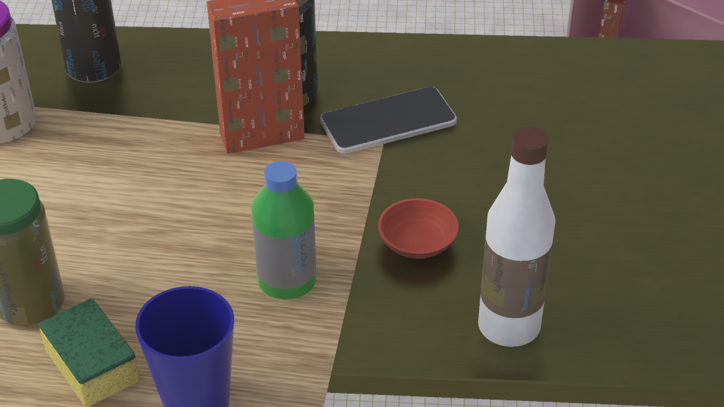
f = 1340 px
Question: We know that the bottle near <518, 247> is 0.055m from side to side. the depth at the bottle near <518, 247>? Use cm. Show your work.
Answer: True size = 5.5 cm (given)
Opposite edges: (485, 233), (552, 239)
Size in pixels = sqrt((552 - 485)**2 + (239 - 233)**2) = 67 px
Depth = focal length * true size / size in pixels = 1340 * 5.5 / 67 = 110.0 cm
